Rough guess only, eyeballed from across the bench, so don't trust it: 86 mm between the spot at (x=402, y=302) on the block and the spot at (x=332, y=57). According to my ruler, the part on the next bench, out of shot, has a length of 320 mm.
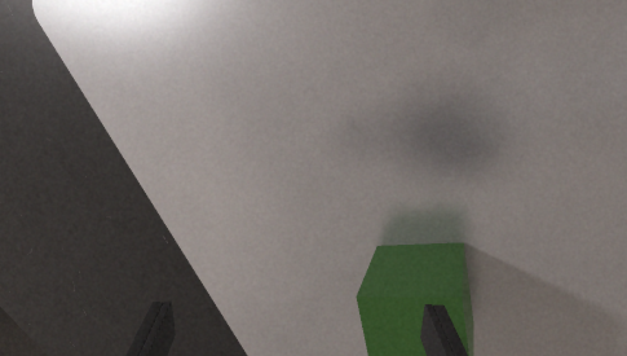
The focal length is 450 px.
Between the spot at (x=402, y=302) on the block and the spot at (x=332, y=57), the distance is 116 mm.
